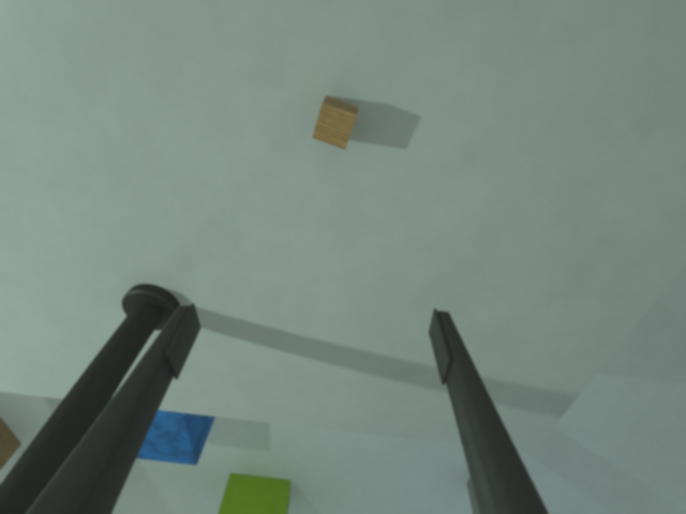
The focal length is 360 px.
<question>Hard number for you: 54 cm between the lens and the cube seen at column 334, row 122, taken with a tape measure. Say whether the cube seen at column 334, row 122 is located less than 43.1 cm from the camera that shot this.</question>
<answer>Nope</answer>
